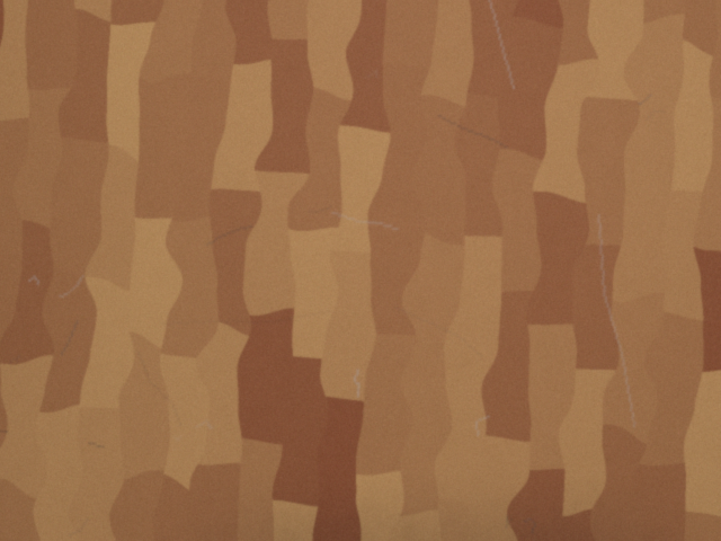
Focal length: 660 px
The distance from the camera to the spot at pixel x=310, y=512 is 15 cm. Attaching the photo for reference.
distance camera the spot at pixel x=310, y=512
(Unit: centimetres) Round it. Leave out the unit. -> 15
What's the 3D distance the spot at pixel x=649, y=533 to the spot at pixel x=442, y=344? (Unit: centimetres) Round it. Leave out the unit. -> 6
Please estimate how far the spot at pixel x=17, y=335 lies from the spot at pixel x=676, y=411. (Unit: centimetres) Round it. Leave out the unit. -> 15
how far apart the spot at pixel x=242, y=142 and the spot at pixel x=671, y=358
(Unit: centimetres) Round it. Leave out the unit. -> 11
